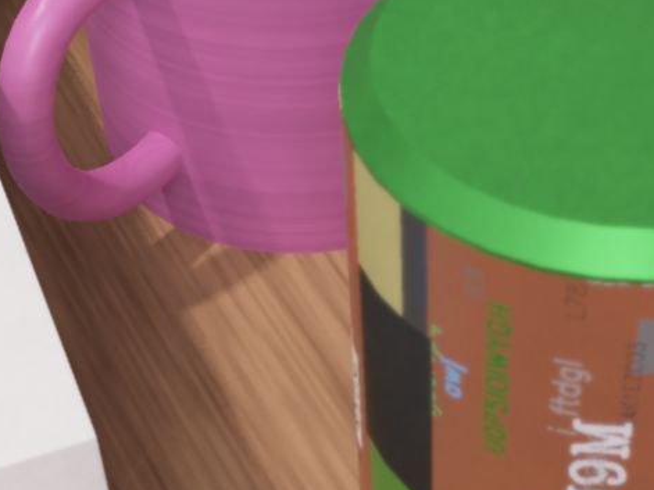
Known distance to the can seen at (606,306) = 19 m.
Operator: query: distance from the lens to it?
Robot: I think there's been a mix-up: it looks like 19 cm, not 19 m.
